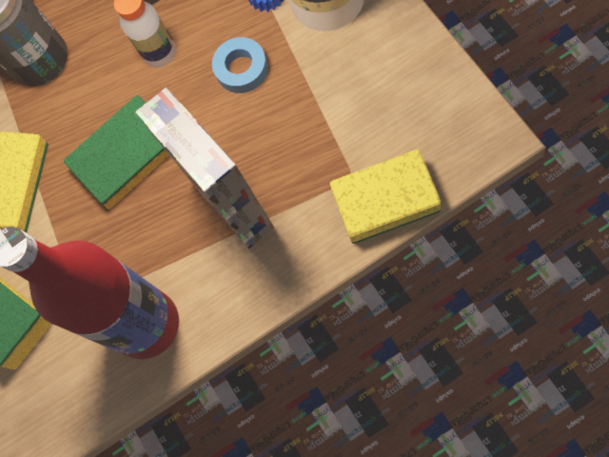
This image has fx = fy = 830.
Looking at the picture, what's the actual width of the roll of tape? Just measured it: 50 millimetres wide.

According to the information above, 50 millimetres.

